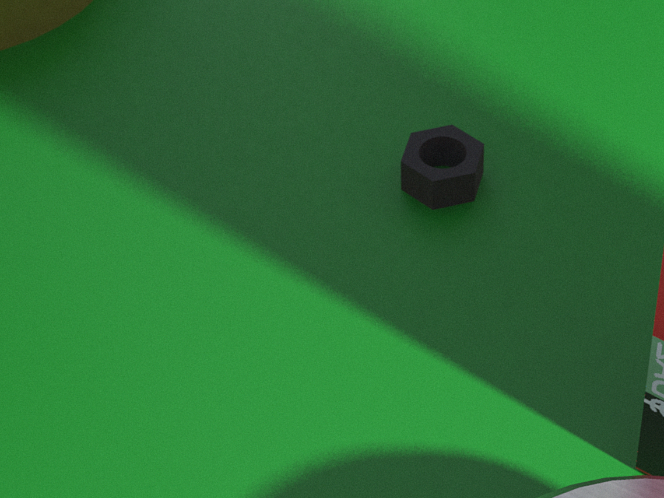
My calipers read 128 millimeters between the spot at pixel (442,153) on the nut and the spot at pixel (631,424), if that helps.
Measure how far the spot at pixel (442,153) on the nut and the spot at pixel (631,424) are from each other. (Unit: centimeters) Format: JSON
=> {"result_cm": 12.8}
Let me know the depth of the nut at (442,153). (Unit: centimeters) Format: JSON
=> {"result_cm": 64.1}
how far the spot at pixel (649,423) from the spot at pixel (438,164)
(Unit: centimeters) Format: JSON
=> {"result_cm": 14.8}
